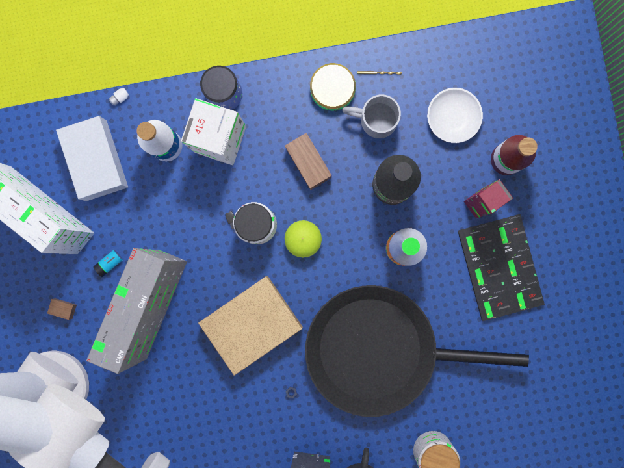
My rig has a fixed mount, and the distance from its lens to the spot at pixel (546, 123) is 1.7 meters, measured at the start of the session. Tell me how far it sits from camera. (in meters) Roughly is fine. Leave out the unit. 1.7
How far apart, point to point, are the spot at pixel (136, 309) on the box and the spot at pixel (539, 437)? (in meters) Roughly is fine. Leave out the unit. 0.6
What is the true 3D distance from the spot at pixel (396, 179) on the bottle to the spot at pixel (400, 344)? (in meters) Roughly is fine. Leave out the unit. 0.3
